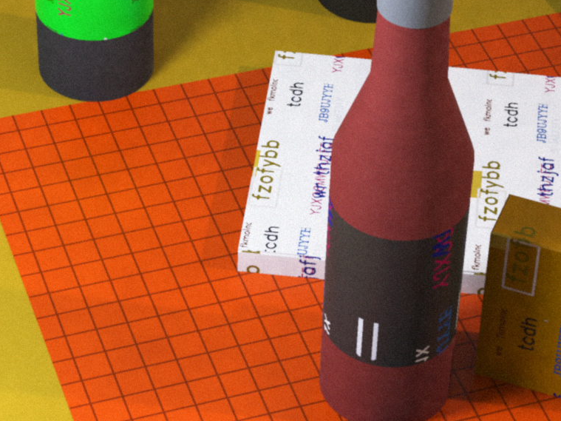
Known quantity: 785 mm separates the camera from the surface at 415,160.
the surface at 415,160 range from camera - 785 mm
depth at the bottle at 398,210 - 794 mm
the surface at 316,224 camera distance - 931 mm
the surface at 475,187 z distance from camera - 950 mm
